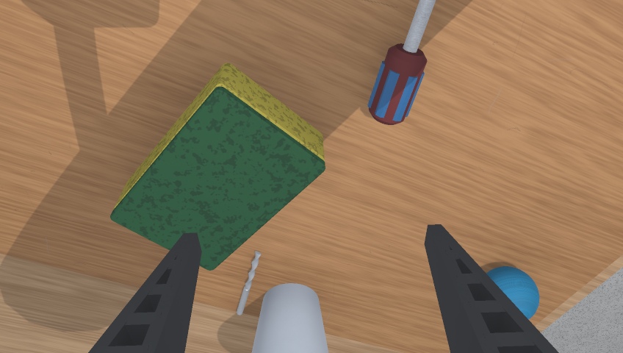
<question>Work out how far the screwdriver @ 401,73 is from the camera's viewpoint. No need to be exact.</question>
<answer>9 inches.</answer>
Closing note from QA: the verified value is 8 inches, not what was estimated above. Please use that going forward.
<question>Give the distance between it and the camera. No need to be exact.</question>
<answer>8 inches.</answer>
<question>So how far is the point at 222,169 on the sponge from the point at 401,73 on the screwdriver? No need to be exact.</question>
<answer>4 inches.</answer>
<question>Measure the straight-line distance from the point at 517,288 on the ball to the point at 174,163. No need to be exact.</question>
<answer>9 inches.</answer>
